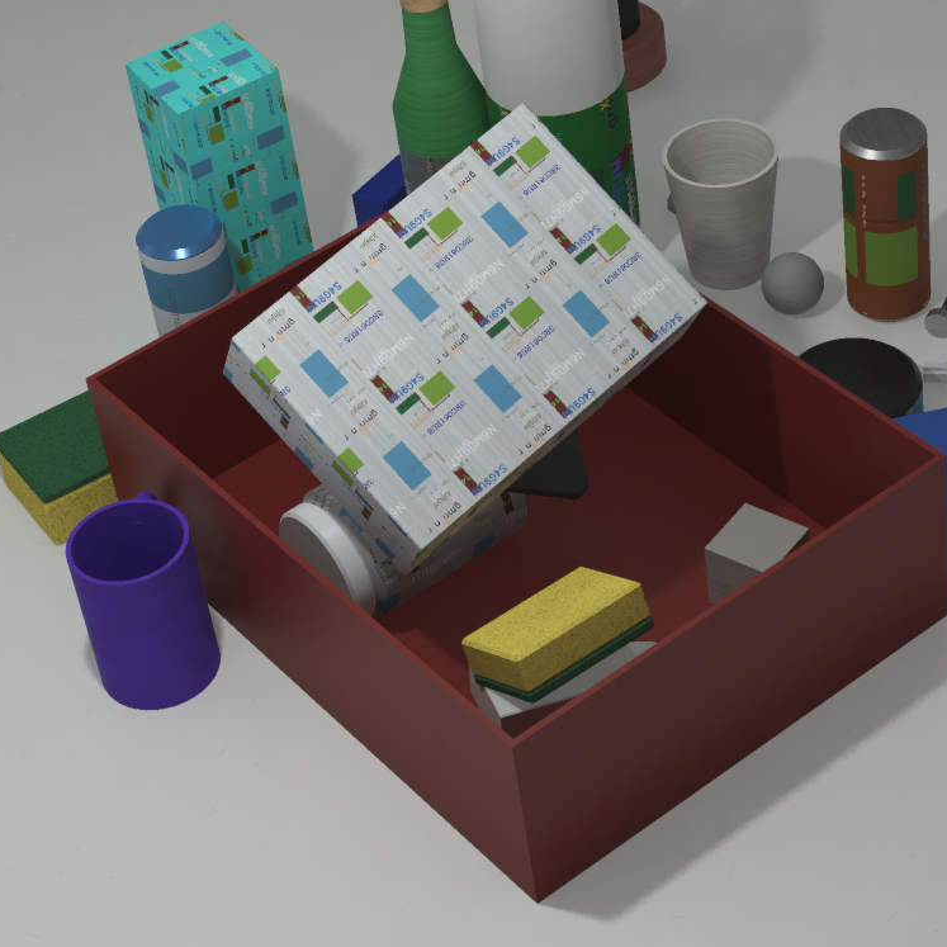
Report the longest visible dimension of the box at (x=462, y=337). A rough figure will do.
about 22 centimetres
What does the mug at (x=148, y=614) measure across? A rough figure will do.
about 7 centimetres
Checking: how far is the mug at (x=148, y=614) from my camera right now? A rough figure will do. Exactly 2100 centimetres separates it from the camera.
It looks closer to 160 centimetres, so I'd double-check that 2100 centimetres.
